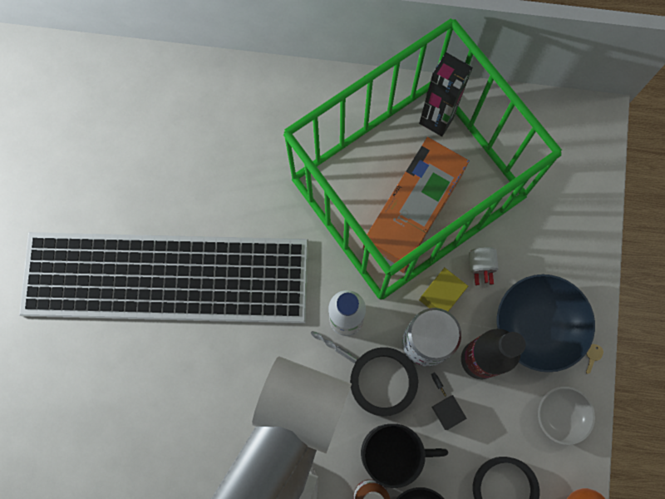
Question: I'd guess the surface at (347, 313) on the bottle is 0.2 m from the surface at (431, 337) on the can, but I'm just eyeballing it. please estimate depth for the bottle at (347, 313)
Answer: 1.074 m.

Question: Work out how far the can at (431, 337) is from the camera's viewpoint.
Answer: 1.113 m.

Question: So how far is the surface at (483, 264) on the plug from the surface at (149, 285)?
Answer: 0.506 m.

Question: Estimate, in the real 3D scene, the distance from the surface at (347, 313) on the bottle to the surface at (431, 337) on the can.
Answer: 0.13 m.

